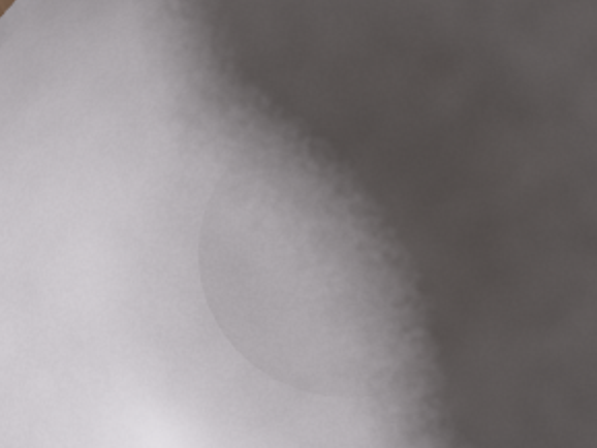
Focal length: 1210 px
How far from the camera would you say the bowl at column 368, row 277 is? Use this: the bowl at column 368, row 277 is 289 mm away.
289 mm
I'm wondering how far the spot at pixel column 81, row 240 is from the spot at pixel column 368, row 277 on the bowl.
68 mm
